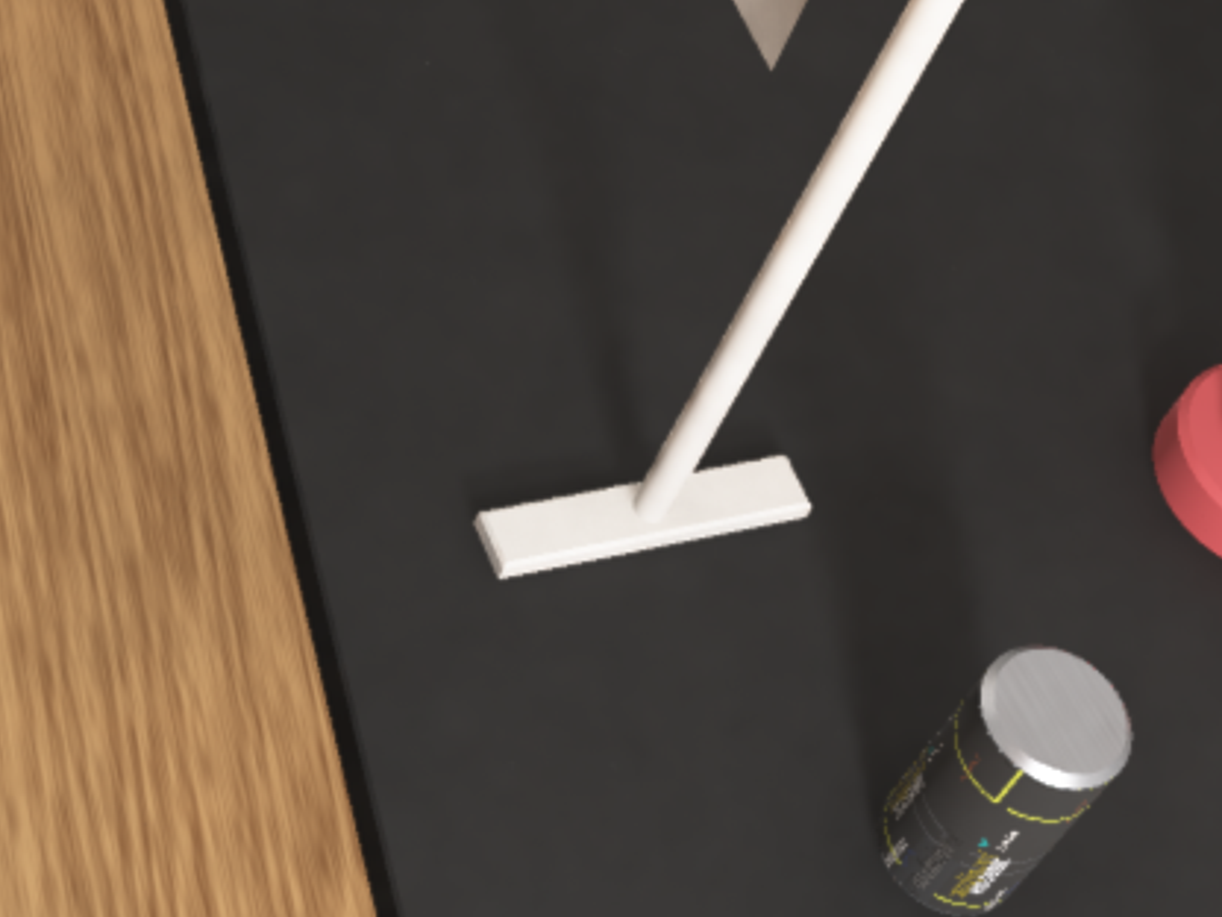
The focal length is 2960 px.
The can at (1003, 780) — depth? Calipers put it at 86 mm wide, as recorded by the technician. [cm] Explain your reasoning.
Real span ≈ 8.6 cm (from the question)
Edges: (943, 728), (1061, 833)
Apparent span = √((1061 - 943)² + (833 - 728)²) = 158 px
Depth = focal length · real span / apparent span = 2960 · 8.6 / 158 = 161.1 cm
